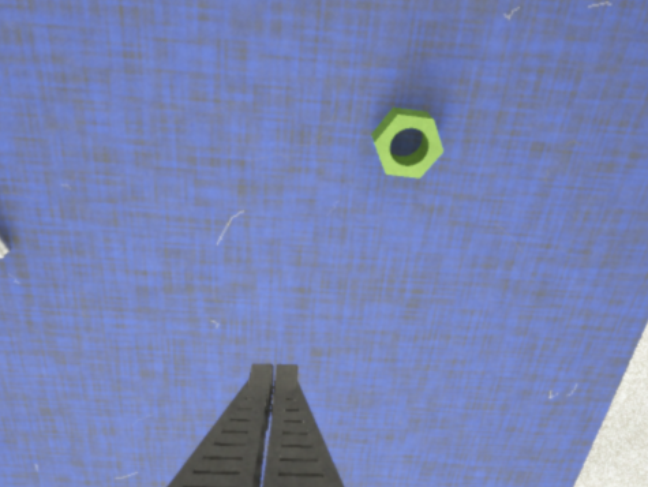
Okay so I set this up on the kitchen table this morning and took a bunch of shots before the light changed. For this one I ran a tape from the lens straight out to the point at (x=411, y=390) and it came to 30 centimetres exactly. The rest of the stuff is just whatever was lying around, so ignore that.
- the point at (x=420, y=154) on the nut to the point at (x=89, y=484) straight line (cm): 28
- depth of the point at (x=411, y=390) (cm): 30
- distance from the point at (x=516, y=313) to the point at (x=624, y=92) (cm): 12
